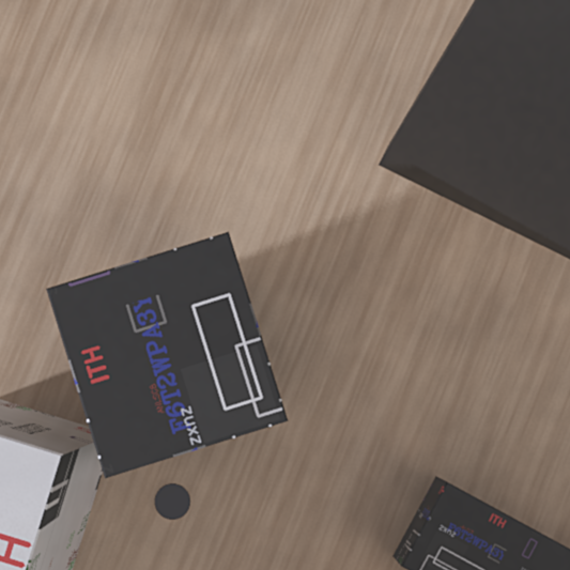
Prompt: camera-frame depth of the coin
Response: 71.7cm

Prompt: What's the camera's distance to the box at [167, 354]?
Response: 52.1cm

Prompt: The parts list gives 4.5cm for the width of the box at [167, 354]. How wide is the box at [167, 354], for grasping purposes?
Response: 4.5cm

